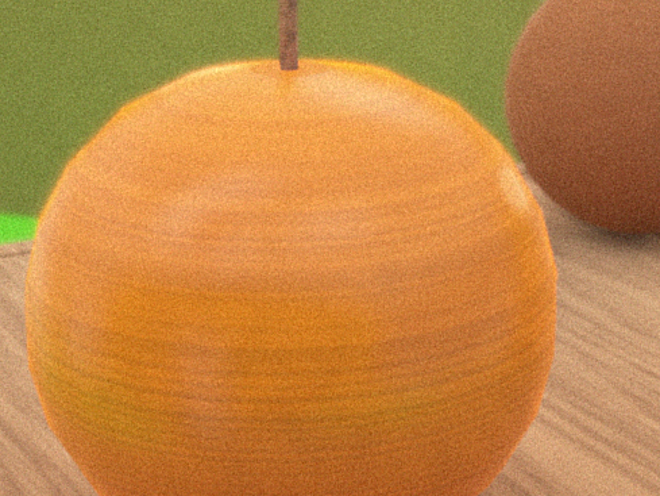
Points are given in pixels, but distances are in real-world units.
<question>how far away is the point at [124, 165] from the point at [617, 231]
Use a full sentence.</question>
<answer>The distance from the point at [617, 231] to the point at [124, 165] is 18.8 centimeters.</answer>
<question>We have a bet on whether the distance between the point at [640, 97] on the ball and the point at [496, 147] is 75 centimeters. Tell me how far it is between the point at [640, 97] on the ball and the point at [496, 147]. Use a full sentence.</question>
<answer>The direct distance between the point at [640, 97] on the ball and the point at [496, 147] works out to 12.6 centimeters.</answer>
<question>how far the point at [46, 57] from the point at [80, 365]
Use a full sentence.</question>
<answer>As the crow flies, the point at [46, 57] to the point at [80, 365] is 444.8 centimeters.</answer>
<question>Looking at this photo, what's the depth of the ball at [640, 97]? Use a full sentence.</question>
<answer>Along the camera's viewing axis, the ball at [640, 97] is 38.5 centimeters out.</answer>
